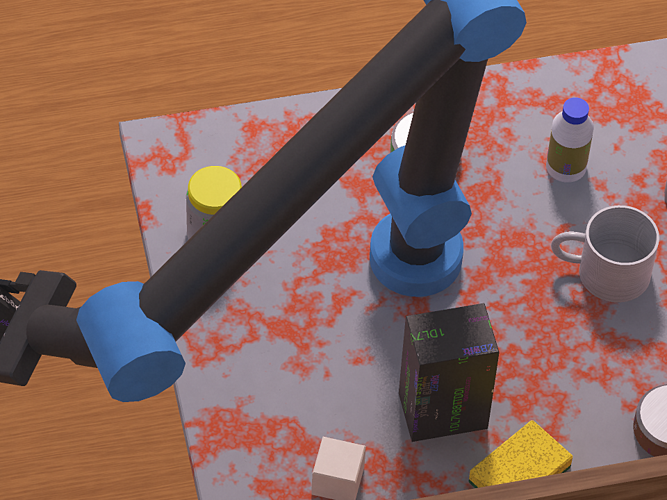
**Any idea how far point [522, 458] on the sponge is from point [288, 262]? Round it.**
0.4 meters.

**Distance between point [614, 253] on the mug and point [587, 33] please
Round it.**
1.3 meters.

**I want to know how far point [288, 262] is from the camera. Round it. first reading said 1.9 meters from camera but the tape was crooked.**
3.1 meters.

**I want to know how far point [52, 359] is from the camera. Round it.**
3.9 meters.

